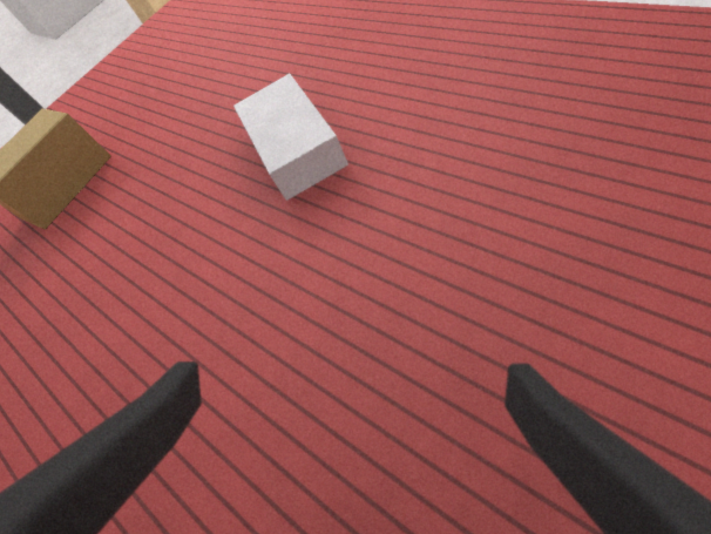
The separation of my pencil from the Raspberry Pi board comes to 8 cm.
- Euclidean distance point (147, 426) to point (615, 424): 14 cm
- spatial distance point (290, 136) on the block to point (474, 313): 14 cm
